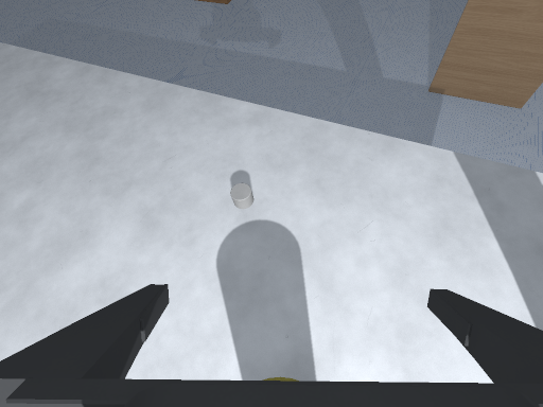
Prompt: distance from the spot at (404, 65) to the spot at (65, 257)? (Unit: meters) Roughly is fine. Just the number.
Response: 1.91

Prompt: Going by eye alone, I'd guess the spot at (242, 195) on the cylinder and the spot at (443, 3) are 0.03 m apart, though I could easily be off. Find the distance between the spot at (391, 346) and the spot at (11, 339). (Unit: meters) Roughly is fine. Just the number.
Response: 0.42

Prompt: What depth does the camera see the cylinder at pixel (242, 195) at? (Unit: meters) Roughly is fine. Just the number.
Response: 0.36

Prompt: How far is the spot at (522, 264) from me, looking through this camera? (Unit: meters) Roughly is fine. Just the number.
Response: 0.3

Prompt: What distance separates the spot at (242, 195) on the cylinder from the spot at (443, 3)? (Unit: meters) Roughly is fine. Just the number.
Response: 2.52

